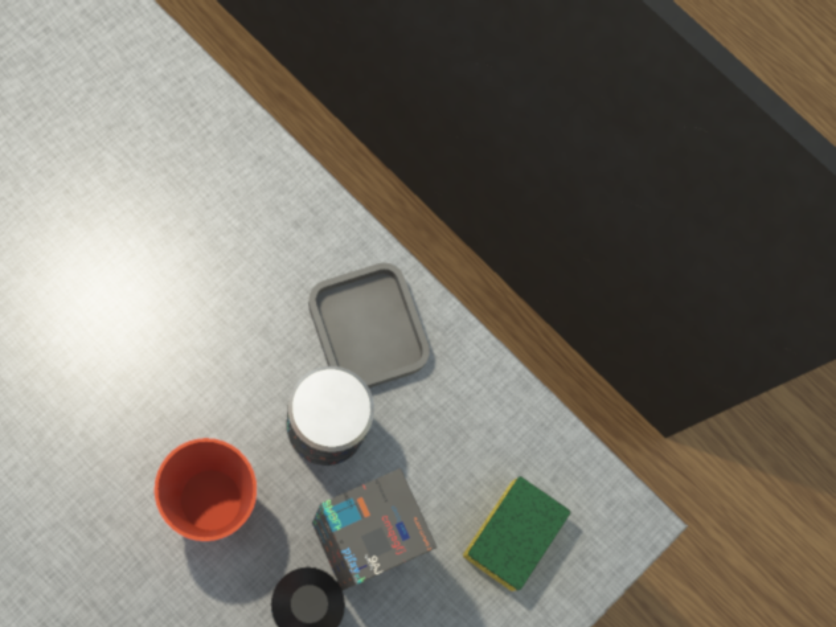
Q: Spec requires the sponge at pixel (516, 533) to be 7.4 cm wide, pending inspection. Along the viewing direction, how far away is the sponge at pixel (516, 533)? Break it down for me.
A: Real span: about 5.7 cm
Edge pixels: (490, 516), (544, 552)
Apparent span = sqrt((544 - 490)^2 + (552 - 516)^2) = 65 px
Focal length: about 1310 px
Depth = focal length * real span / apparent span = 1310 * 5.7 / 65 = 114.9 cm
